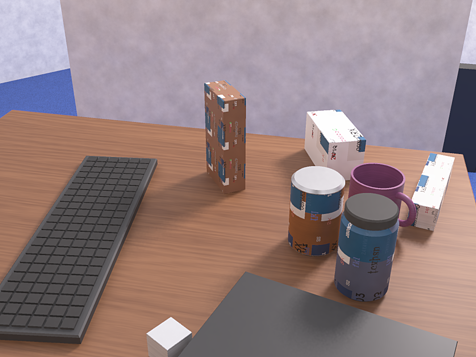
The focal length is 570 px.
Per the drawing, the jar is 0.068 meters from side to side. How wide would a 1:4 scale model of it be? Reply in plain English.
It works out to 0.017 meters.

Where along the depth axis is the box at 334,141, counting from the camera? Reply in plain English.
0.95 meters from the camera.

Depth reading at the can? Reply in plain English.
The camera is 0.763 meters from the can.

